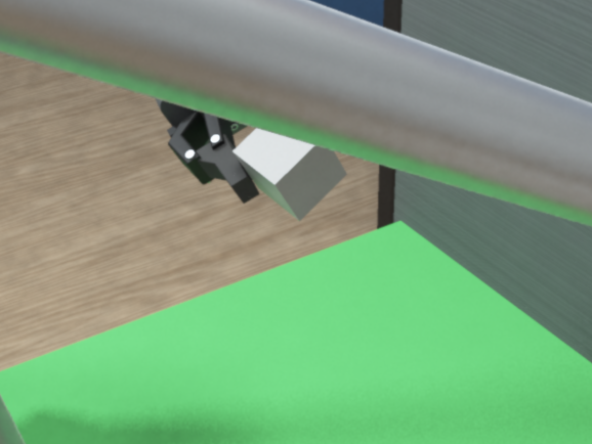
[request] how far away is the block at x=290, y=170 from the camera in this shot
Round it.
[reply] 52 cm
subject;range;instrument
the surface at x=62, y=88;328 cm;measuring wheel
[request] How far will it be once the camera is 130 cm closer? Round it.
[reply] 198 cm
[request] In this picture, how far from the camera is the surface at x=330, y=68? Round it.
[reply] 37 cm
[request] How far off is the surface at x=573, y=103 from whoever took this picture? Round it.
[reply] 43 cm
